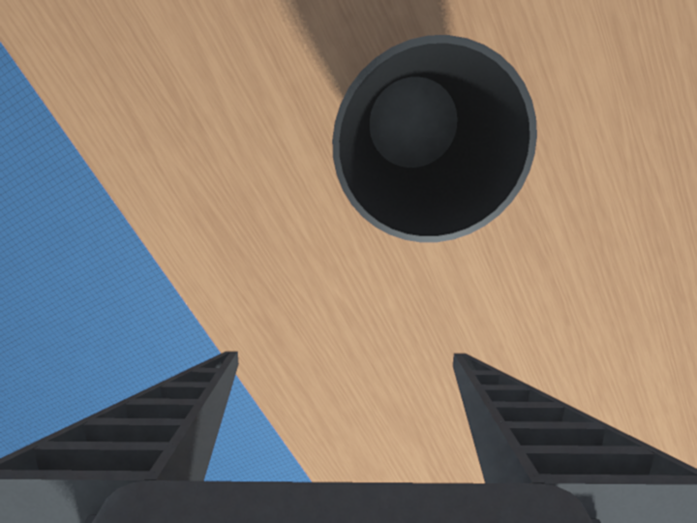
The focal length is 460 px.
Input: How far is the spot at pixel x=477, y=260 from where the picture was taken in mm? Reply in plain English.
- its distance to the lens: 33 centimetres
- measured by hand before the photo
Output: The camera sees the spot at pixel x=477, y=260 at a depth of 330 mm.
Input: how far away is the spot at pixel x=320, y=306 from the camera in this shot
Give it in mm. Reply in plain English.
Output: Seen from the camera, the spot at pixel x=320, y=306 lies at a depth of 350 mm.
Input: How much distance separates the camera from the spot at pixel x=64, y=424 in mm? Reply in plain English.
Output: The camera sees the spot at pixel x=64, y=424 at a depth of 1234 mm.
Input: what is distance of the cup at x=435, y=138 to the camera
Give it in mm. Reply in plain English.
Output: The z-distance from the camera to the cup at x=435, y=138 is 296 mm.
